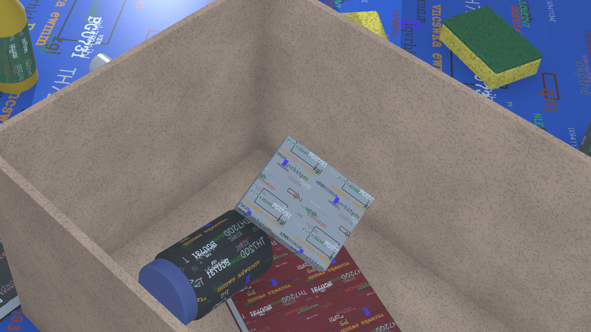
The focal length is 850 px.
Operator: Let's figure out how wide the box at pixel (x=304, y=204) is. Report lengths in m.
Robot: 0.09 metres
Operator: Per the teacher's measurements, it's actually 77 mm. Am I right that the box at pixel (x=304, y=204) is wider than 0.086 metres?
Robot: No
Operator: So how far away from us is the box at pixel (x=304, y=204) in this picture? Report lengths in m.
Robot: 0.595 metres
